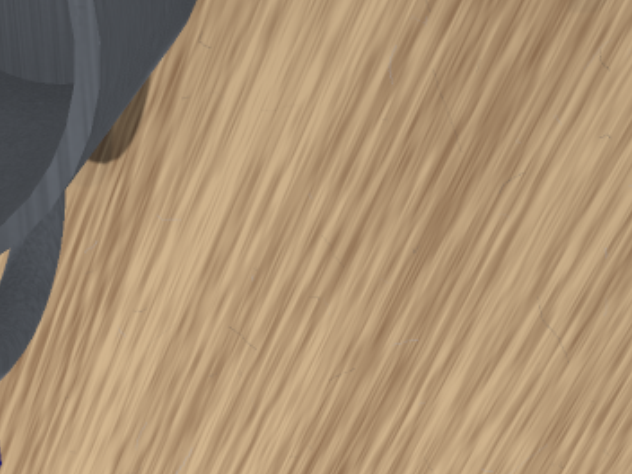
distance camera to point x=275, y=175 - 8.9 inches
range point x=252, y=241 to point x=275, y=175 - 0.7 inches
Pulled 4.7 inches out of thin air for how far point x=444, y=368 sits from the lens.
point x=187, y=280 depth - 9.3 inches
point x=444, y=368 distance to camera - 9.7 inches
